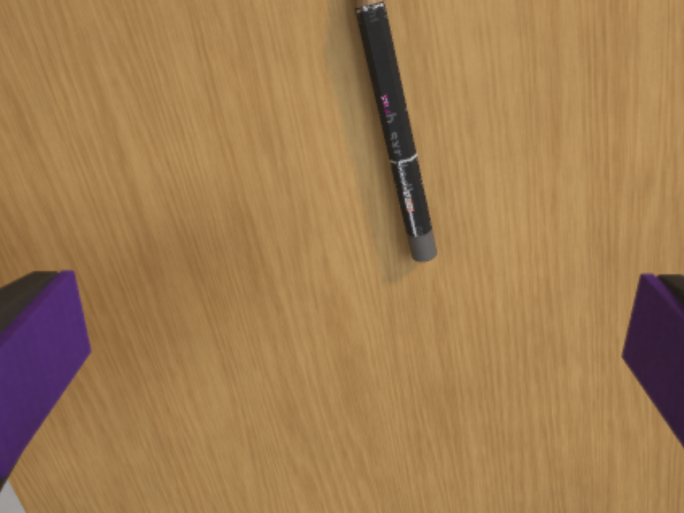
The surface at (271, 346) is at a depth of 279 mm.
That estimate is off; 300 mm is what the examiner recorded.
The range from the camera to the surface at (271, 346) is 300 mm.
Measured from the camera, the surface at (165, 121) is 255 mm away.
